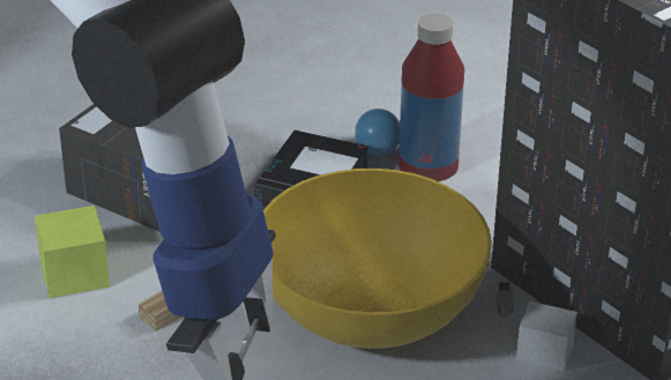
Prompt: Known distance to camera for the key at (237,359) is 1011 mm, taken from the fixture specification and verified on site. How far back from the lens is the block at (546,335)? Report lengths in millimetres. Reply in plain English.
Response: It's 1181 mm away.

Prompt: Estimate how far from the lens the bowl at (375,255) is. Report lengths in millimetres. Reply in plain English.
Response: 1292 mm from the camera.

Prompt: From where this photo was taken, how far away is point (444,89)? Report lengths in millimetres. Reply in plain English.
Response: 1338 mm from the camera.

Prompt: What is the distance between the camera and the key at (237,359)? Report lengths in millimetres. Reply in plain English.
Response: The camera is 1011 mm from the key at (237,359).

